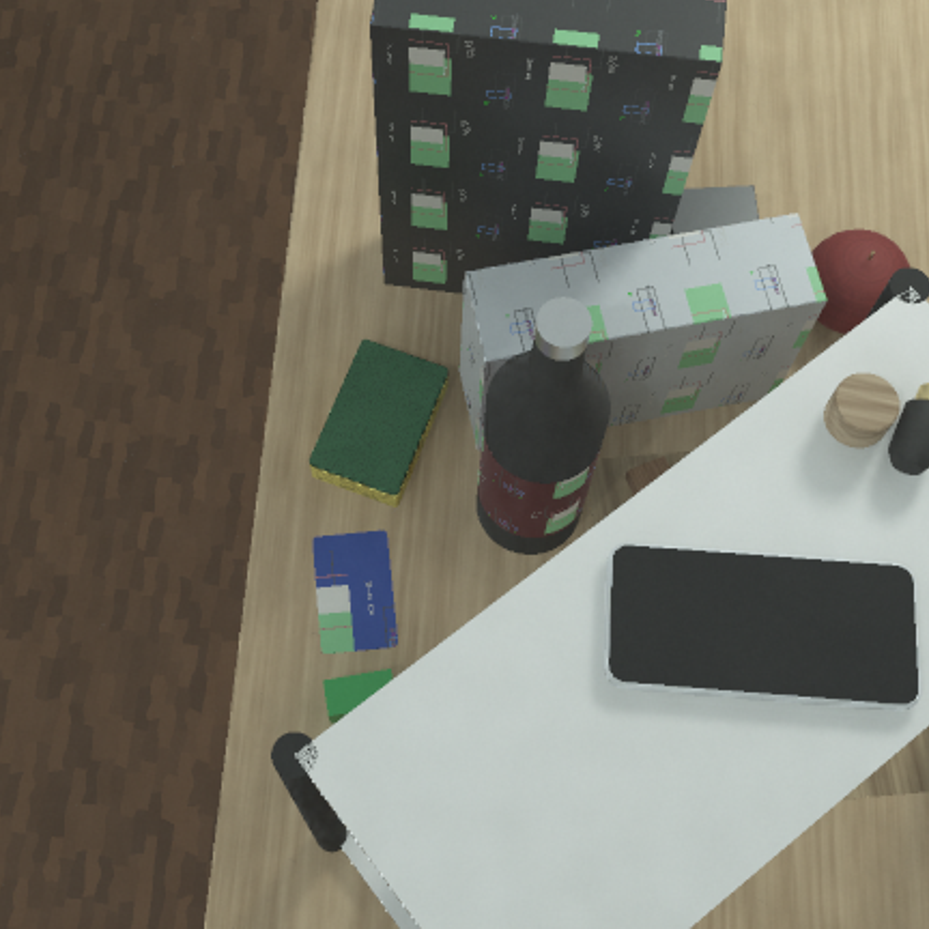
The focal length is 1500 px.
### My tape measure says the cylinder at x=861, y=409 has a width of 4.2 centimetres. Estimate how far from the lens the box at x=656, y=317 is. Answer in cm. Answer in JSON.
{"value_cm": 130.3}

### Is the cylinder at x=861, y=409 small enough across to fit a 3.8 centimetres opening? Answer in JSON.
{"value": false}

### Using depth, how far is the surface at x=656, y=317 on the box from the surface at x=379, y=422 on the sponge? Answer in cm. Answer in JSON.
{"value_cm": 30.2}

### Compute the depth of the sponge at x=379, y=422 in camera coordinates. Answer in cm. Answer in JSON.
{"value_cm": 146}

